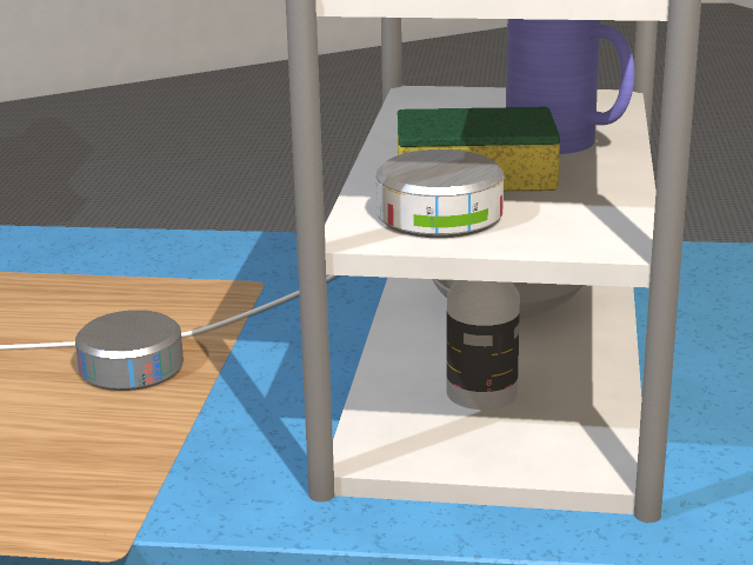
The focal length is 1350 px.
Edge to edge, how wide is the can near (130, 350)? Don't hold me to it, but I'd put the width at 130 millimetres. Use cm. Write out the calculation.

Depth ≈ 108.2 cm
Edges: (76, 356), (182, 344)
Size in pixels = √((182 - 76)² + (356 - 344)²) = 107 px
Actual size = depth × size in pixels / focal length = 108.2 × 107 / 1350 = 8.6 cm
